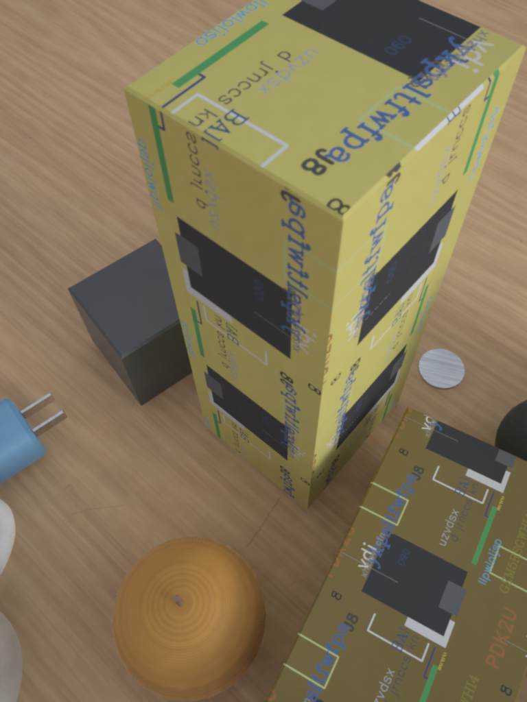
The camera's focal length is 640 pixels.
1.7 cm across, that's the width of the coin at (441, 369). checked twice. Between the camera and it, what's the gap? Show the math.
True span ~ 1.7 cm (your figure)
Edges: (419, 362), (463, 376)
Span in the image = sqrt((463 - 419)**2 + (376 - 362)**2) = 46 px
Distance = focal length * true span / span in the image = 640 * 1.7 / 46 = 23.7 cm
